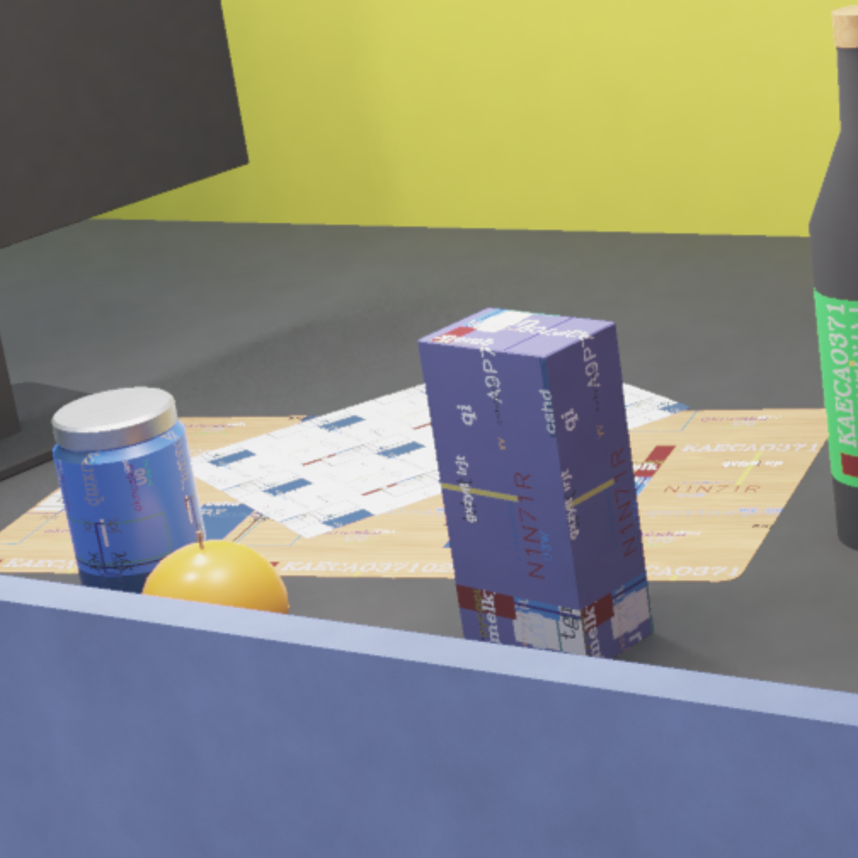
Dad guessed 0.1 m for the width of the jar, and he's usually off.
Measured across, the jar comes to 0.07 m.
